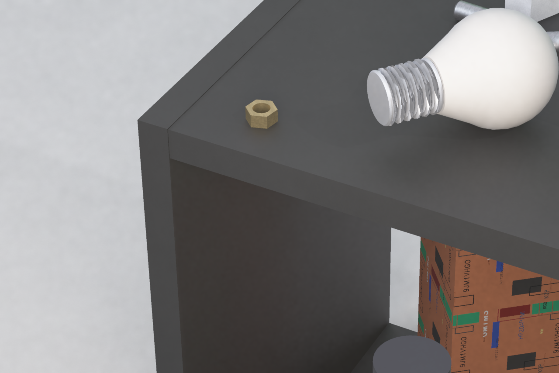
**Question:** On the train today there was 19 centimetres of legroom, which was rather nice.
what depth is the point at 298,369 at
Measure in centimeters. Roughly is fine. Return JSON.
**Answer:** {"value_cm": 109}

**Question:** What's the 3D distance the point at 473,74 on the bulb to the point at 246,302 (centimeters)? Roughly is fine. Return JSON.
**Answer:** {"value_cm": 23}

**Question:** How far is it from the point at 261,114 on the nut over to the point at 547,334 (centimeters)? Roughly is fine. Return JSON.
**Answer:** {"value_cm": 25}

